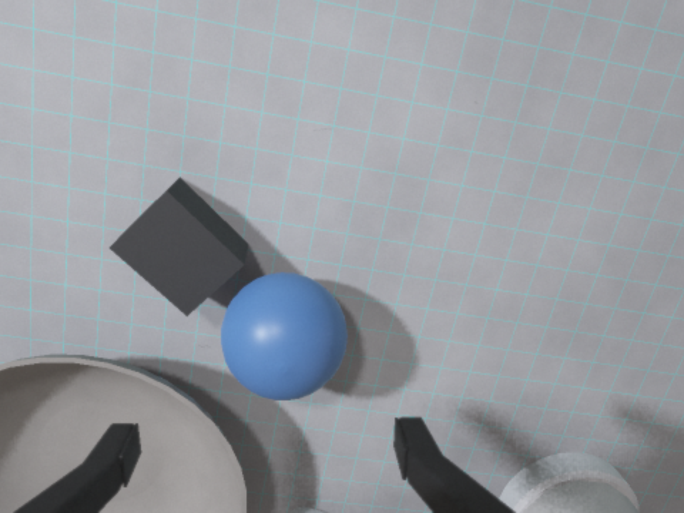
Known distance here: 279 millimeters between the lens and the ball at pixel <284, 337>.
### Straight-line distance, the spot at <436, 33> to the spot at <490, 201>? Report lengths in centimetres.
around 10.4 cm

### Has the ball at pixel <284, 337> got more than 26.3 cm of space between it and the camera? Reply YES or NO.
YES

